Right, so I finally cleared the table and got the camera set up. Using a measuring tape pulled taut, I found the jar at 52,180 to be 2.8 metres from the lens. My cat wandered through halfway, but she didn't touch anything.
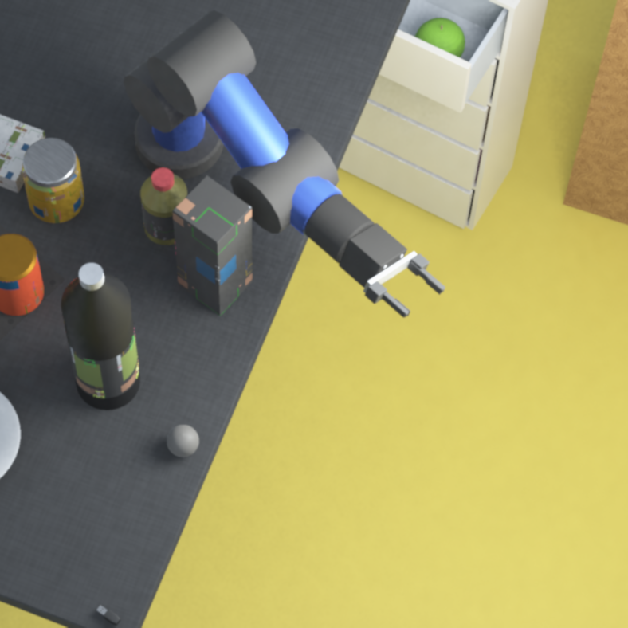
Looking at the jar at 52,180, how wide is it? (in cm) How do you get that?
Distance ≈ 280.0 cm (given)
Opposite edges: (26, 185), (80, 174)
Size in pixels = √((80 - 26)² + (185 - 174)²) = 55 px
Focal length ≈ 2020 px
Actual size = distance · size in pixels / focal length = 280.0 · 55 / 2020 = 7.6 cm
